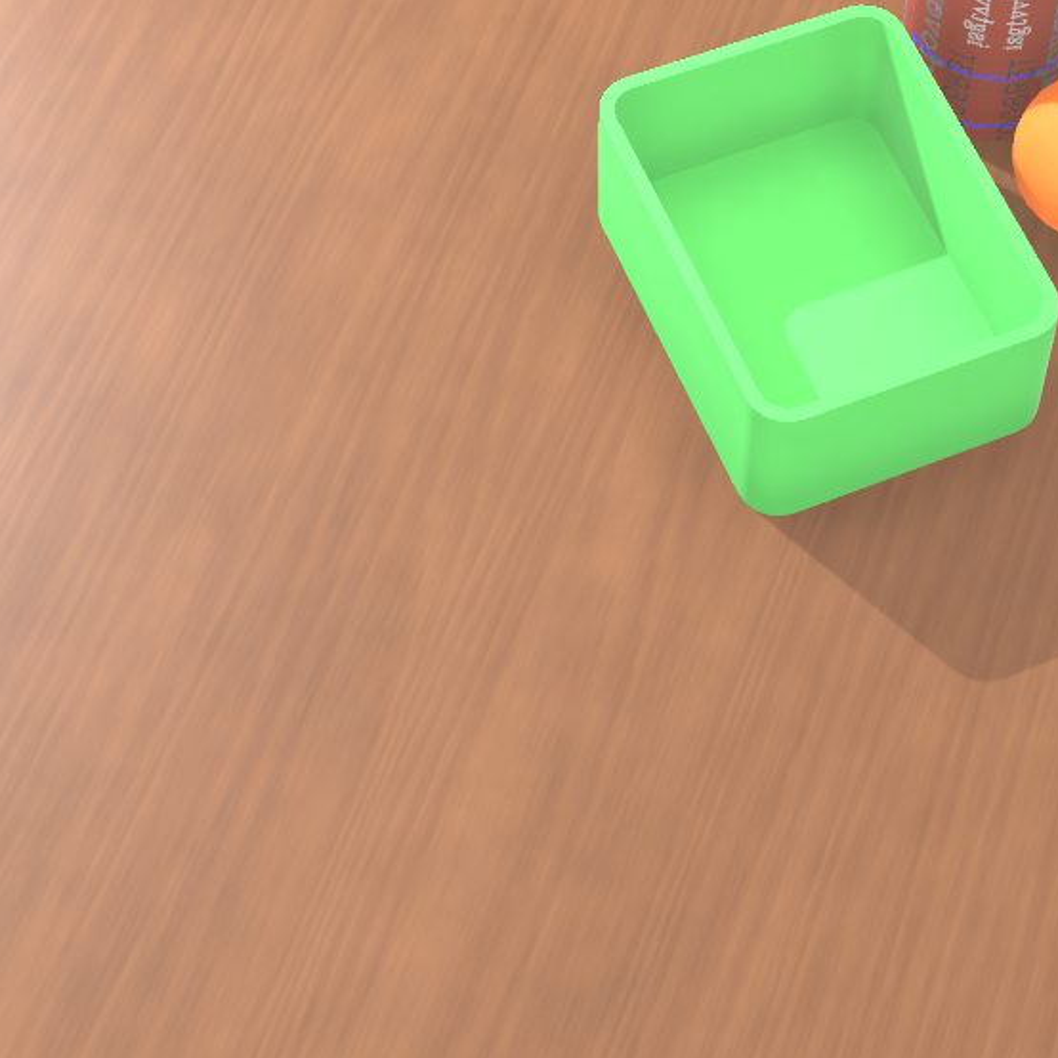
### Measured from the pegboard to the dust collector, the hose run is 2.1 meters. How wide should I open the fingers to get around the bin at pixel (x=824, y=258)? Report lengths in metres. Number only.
0.16

